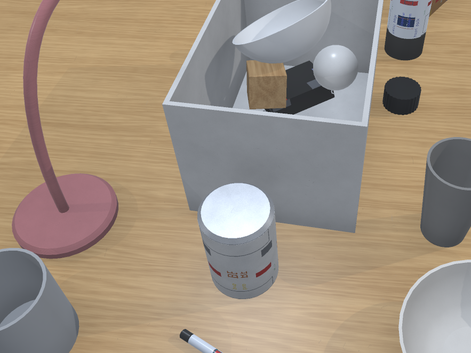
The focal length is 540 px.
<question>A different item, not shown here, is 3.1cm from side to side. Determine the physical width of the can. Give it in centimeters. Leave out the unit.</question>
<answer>7</answer>
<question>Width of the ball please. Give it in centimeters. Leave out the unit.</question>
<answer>5.5</answer>
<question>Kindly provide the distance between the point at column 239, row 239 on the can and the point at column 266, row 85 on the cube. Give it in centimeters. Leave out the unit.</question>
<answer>23</answer>
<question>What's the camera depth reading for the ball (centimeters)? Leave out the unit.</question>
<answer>65.1</answer>
